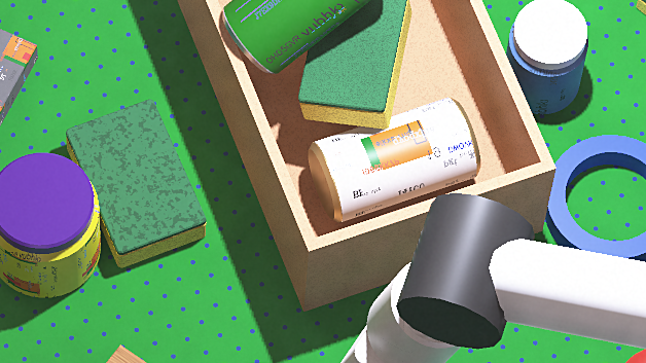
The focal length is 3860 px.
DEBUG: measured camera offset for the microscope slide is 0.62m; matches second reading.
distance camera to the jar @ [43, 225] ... 2.91m.
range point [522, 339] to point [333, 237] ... 0.19m.
